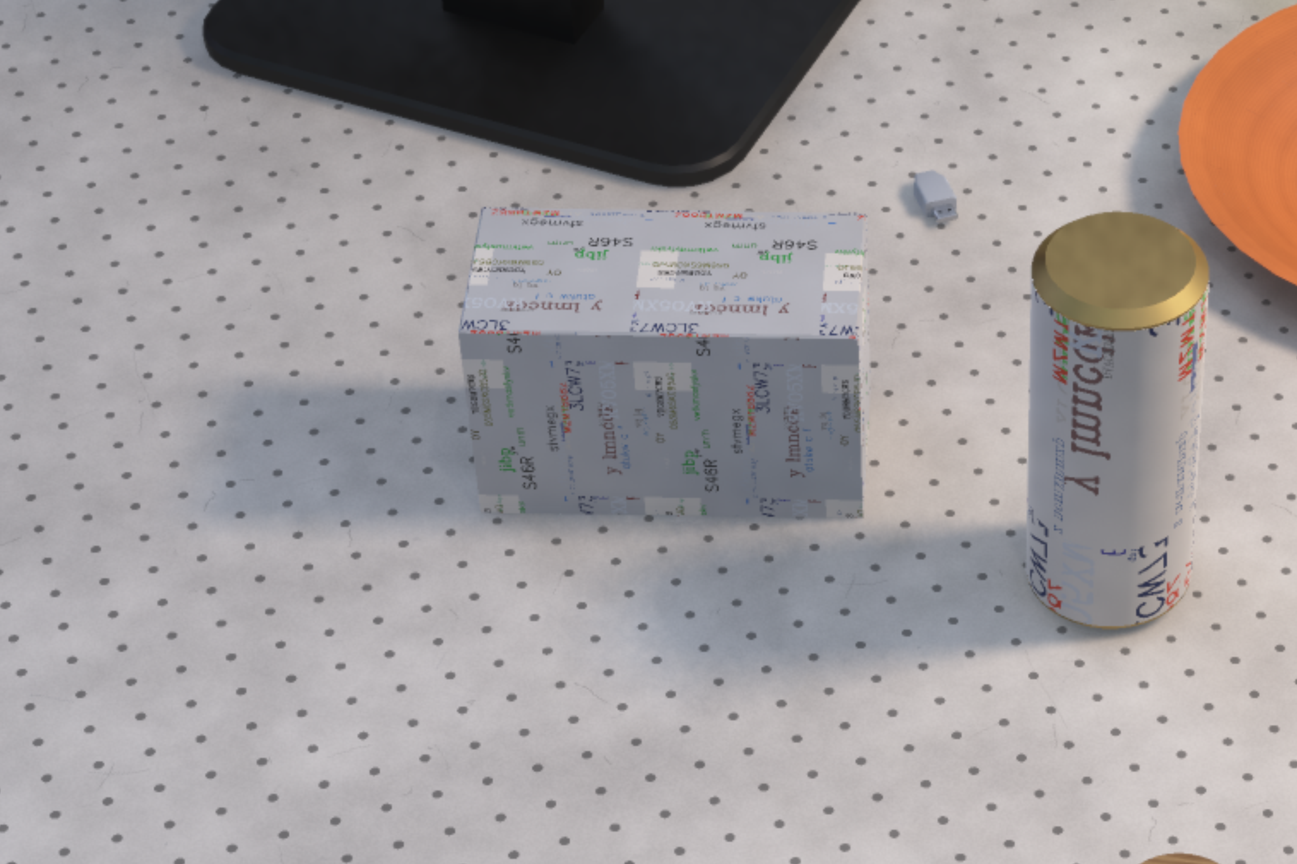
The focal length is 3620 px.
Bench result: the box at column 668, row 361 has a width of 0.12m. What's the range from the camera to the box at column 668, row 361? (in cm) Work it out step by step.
Real span ≈ 12.0 cm (given)
Edge pixels: (462, 359), (867, 366)
Span in pixels = sqrt((867 - 462)^2 + (366 - 359)^2) = 405 px
Distance = focal length * real span / span in pixels = 3620 * 12.0 / 405 = 107.3 cm
